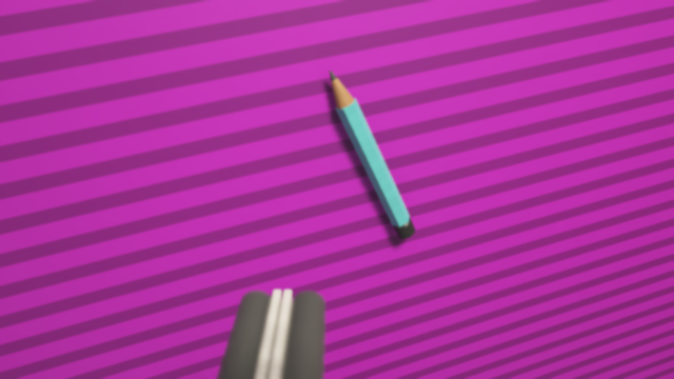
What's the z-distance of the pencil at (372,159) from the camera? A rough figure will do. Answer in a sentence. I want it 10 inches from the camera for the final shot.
Its depth is about 7 inches.

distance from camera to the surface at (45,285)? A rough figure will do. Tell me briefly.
Somewhere near 7 inches.

